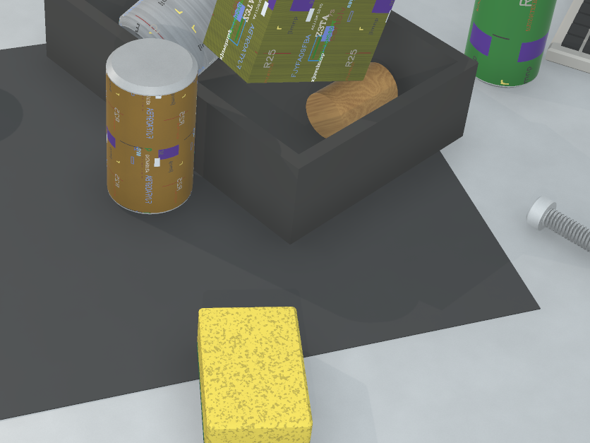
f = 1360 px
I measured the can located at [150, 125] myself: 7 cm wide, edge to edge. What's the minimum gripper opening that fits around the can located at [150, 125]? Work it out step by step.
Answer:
True span = 7.0 cm (as stated)
Answer: 7.0 cm
